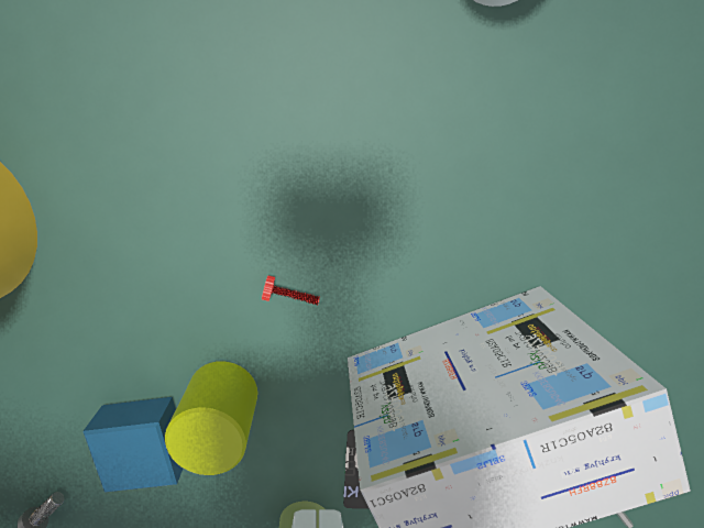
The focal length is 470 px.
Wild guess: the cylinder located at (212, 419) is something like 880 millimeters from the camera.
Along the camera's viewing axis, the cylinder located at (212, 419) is 204 millimeters out.
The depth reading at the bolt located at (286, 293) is 226 millimeters.
